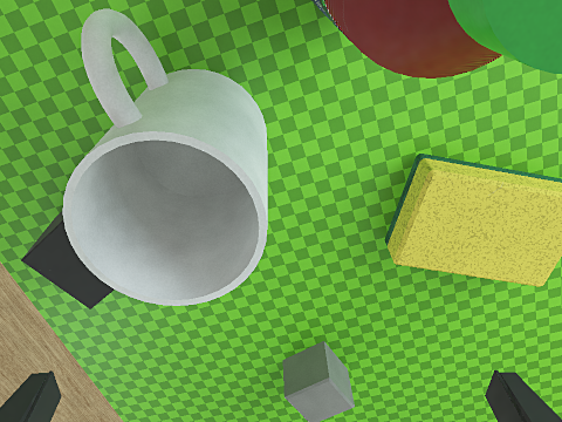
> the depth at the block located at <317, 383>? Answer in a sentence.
The depth of the block located at <317, 383> is 0.293 meters.
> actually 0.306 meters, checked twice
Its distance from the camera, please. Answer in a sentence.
The range from the camera to the block located at <317, 383> is 0.306 meters.
